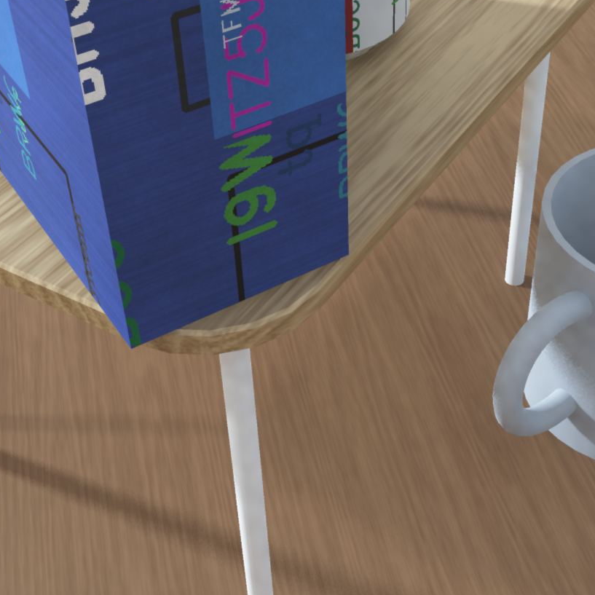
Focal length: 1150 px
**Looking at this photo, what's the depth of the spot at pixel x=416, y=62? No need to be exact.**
0.35 metres

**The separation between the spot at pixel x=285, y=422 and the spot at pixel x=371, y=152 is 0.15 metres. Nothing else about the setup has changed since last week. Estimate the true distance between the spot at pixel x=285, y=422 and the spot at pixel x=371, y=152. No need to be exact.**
0.15 metres

